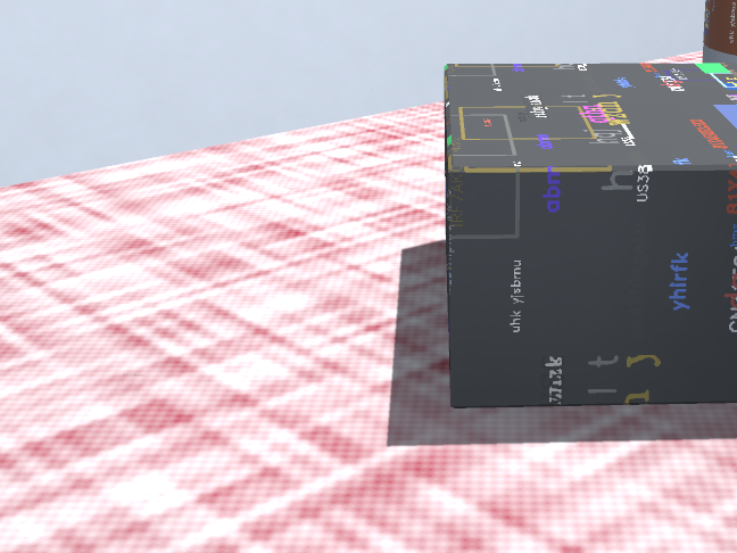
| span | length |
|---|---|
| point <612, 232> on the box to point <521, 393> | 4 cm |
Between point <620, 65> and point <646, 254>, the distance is 11 cm.
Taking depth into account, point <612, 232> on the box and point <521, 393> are 4 cm apart.
